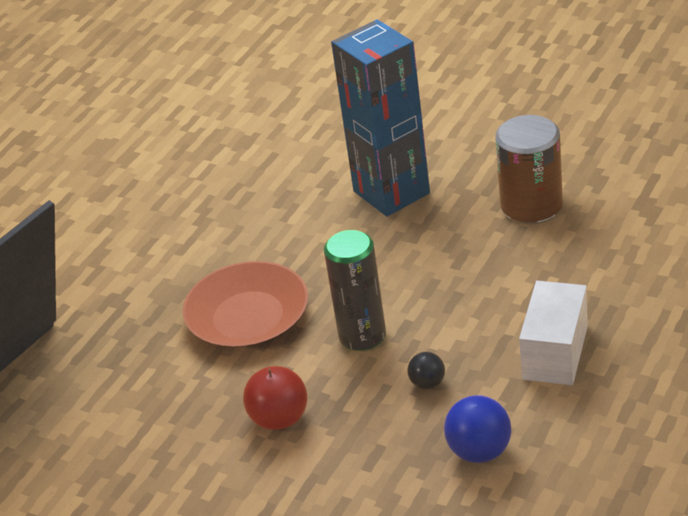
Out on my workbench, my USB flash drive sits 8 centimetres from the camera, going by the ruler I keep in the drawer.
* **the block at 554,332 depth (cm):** 160
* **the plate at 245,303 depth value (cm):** 178
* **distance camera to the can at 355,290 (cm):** 164
